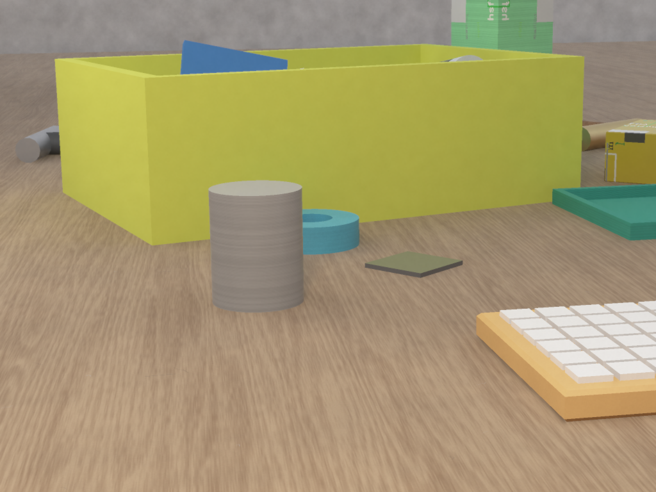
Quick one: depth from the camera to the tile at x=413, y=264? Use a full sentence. The tile at x=413, y=264 sits 79.7 cm from the camera.
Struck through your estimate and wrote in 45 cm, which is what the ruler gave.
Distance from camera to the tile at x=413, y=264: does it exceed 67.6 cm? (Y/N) N.
